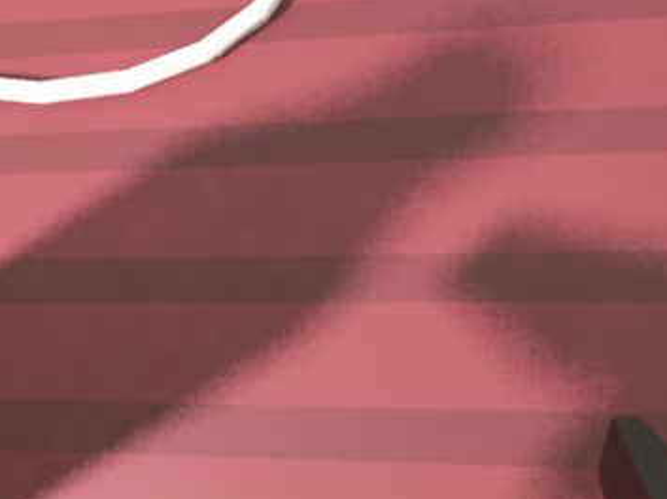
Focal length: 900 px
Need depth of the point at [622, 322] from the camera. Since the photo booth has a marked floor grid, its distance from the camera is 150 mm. 150 mm
